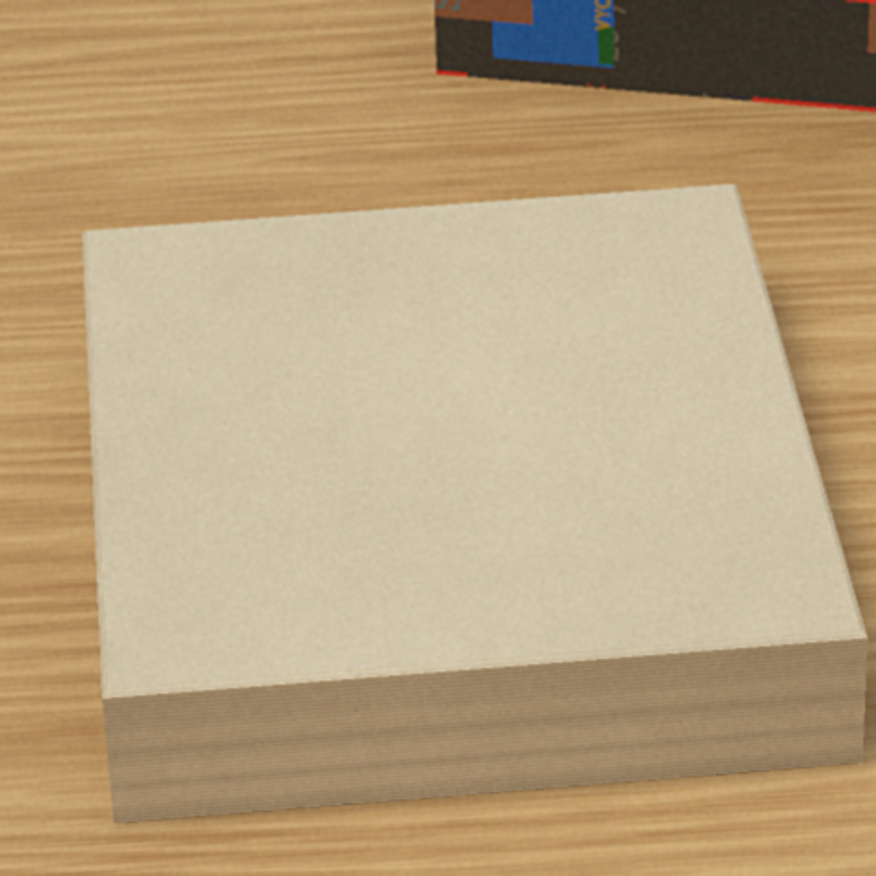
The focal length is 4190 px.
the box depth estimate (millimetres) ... 549
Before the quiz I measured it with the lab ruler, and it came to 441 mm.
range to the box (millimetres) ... 441
